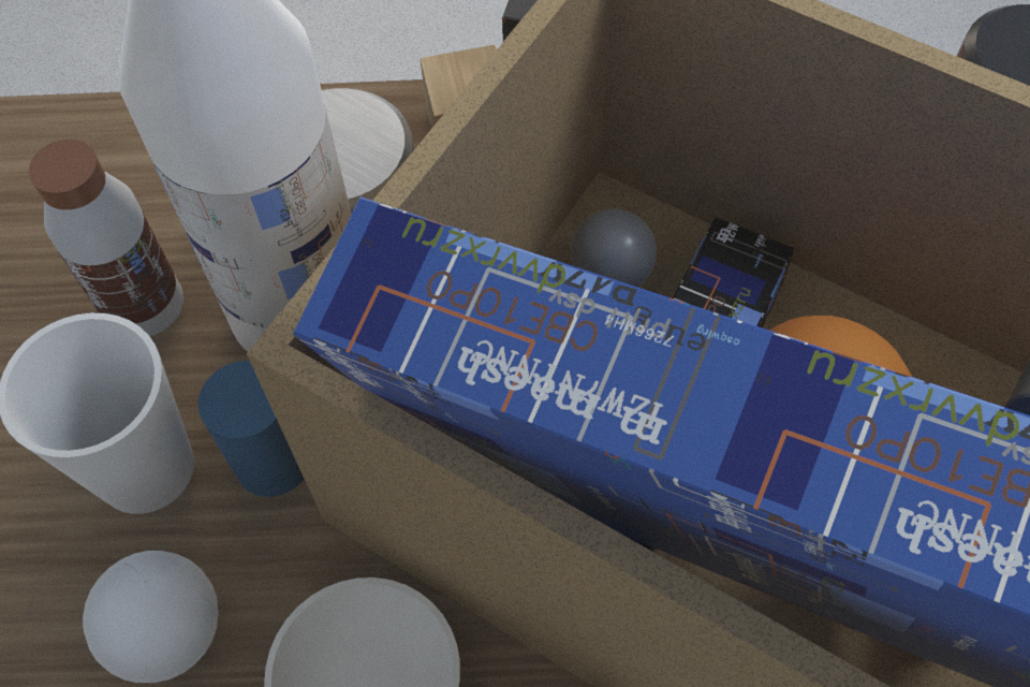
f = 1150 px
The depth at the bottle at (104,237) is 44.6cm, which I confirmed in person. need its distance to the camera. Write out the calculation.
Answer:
Distance = 44.6 cm (as stated)
There's nothing to calculate: the depth is 44.6 cm.
